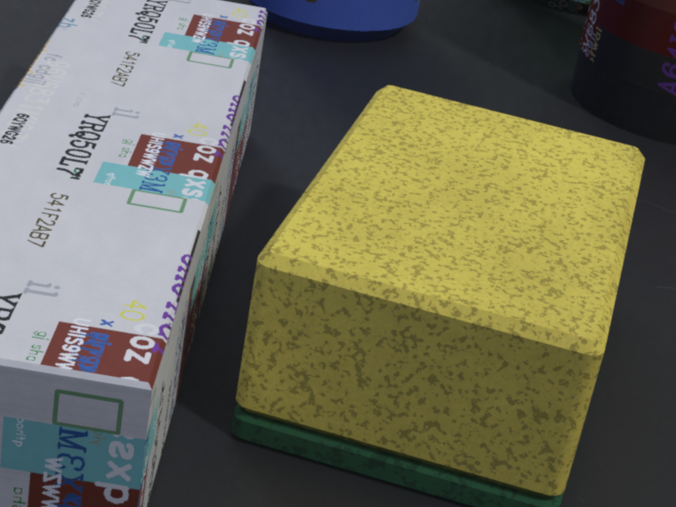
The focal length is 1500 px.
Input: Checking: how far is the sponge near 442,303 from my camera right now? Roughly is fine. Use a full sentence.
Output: The range from the camera to the sponge near 442,303 is 26 centimetres.
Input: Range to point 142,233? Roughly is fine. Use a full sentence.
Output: Point 142,233 is at a depth of 28 centimetres.
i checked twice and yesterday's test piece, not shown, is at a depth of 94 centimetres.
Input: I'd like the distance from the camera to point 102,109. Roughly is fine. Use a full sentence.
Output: Seen from the camera, point 102,109 lies at a depth of 32 centimetres.
